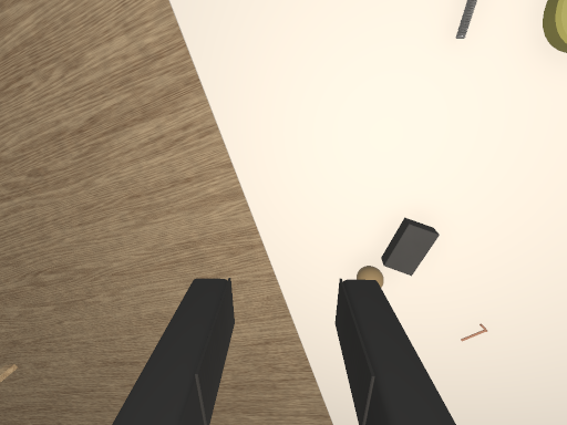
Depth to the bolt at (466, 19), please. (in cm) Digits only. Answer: 27.1
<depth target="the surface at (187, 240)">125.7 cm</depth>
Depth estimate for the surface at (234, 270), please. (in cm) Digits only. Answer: 127.9
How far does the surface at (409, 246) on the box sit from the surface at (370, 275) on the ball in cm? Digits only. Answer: 6.8
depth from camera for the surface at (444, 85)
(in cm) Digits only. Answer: 28.8
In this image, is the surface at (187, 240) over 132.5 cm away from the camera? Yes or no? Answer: No
